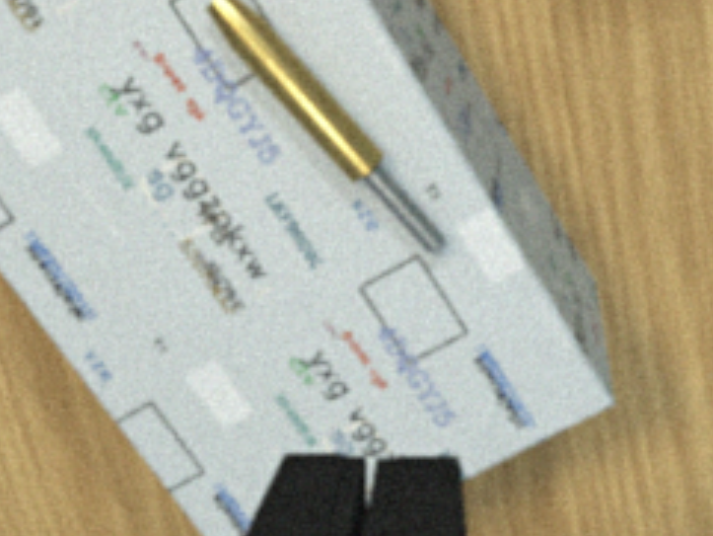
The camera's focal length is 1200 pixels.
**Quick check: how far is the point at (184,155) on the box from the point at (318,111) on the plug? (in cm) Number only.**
3

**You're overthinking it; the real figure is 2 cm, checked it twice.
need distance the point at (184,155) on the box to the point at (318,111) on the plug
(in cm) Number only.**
2

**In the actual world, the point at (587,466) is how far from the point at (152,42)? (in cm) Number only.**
11

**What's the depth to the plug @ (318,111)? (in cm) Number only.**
14

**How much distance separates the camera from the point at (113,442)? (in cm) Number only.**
23

